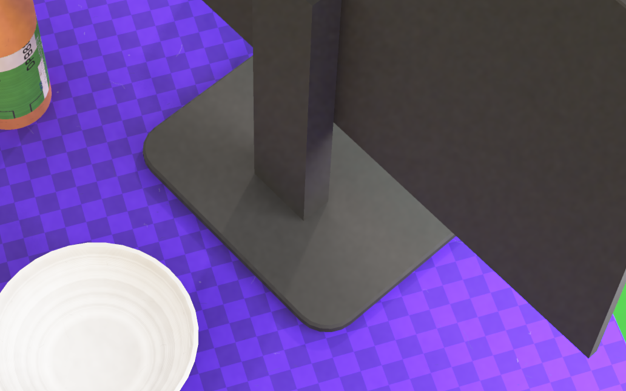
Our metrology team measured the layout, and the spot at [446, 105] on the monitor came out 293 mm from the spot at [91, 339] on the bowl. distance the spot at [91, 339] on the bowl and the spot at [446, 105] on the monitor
293 mm.
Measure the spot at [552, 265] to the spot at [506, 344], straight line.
161 mm.
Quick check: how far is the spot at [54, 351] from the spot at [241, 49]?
253 mm.
